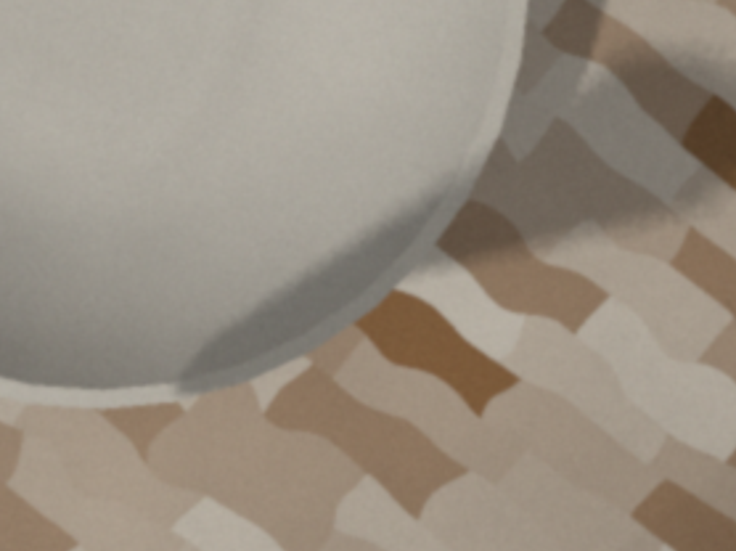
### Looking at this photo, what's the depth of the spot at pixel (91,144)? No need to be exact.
19 cm

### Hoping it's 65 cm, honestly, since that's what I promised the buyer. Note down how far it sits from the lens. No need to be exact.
19 cm

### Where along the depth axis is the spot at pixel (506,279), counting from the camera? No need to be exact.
21 cm

